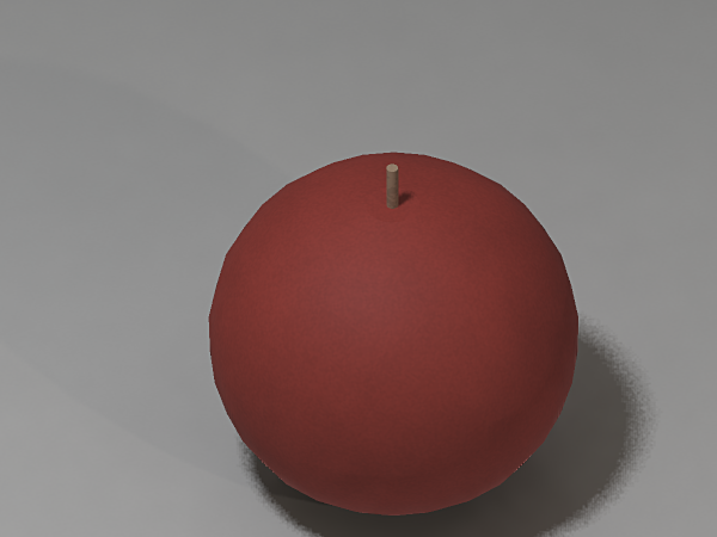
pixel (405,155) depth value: 1.3 metres
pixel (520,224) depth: 1.2 metres
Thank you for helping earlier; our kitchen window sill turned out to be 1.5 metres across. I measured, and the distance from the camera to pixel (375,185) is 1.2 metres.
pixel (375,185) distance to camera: 1.2 metres
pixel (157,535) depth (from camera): 1.2 metres
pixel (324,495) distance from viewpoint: 1.2 metres
